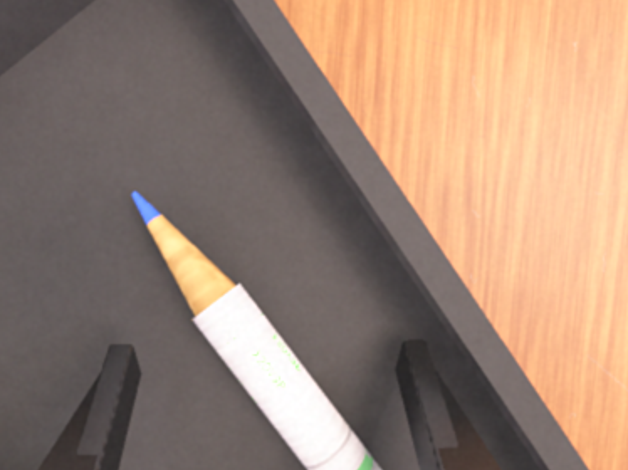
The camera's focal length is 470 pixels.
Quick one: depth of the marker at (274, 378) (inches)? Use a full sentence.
The depth of the marker at (274, 378) is 4.9 inches.
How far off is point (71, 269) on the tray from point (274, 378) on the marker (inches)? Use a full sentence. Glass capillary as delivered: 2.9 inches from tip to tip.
The 3D distance between point (274, 378) on the marker and point (71, 269) on the tray comes to 2.8 inches.
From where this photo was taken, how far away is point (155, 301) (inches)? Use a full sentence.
Point (155, 301) is at a depth of 5.5 inches.
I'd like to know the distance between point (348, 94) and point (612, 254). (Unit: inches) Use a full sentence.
Taking depth into account, point (348, 94) and point (612, 254) are 3.4 inches apart.
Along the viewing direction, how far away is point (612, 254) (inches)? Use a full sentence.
Measured from the camera, point (612, 254) is 5.5 inches away.
